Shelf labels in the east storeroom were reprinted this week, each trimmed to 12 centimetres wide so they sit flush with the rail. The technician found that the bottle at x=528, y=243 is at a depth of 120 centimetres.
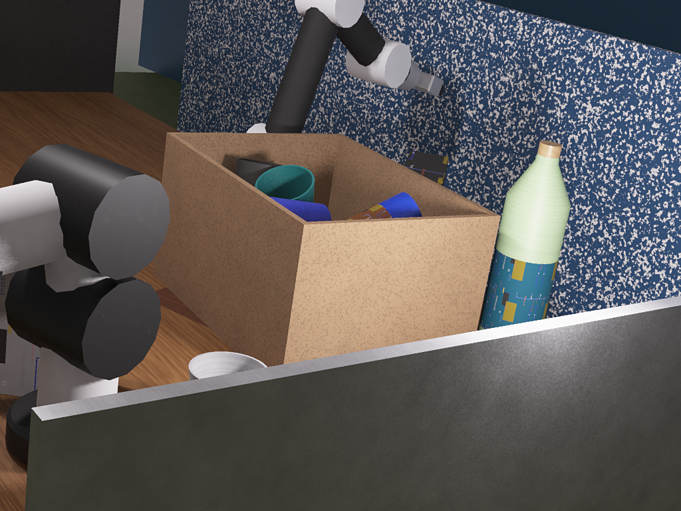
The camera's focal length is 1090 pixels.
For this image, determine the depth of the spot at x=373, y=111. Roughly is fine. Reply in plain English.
The depth is 187 centimetres.
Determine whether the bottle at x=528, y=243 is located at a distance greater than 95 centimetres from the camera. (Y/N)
Y.
